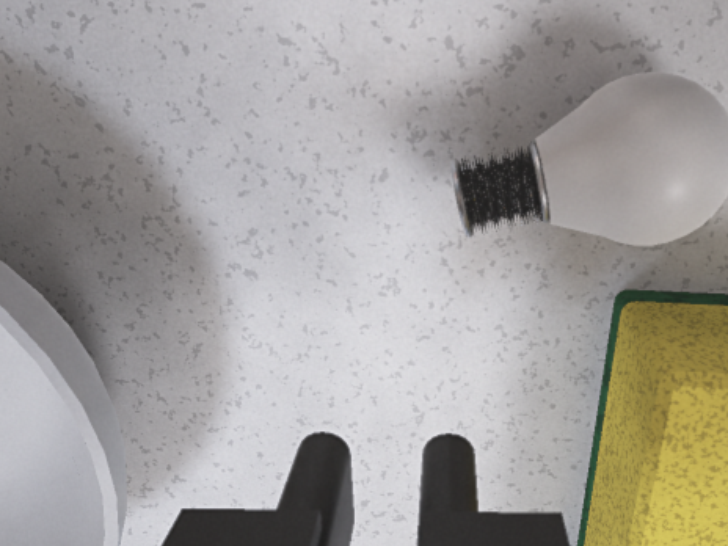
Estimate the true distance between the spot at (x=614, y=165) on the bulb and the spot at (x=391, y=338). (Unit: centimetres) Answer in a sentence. The Euclidean distance from the spot at (x=614, y=165) on the bulb to the spot at (x=391, y=338) measures 7.4 centimetres.
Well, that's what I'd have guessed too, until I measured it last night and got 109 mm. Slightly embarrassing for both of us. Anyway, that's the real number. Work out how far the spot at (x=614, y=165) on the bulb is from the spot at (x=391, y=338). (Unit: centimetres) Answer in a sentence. Between the spot at (x=614, y=165) on the bulb and the spot at (x=391, y=338), the distance is 10.9 centimetres.
